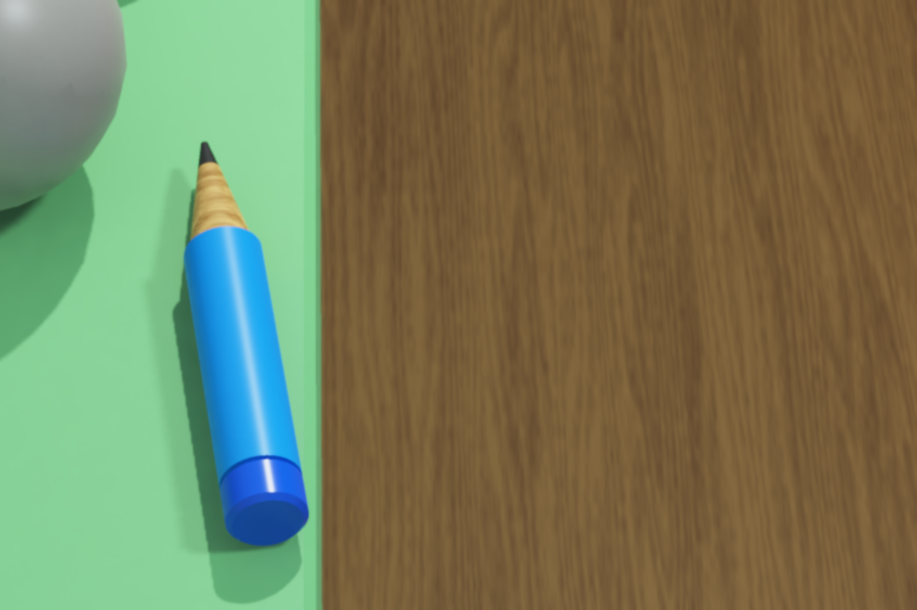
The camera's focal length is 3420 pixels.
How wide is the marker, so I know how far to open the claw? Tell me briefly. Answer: 1.4 cm
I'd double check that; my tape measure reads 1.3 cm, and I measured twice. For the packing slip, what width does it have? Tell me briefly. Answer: Using the given value, 1.3 cm.
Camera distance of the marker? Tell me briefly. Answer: 55 cm.
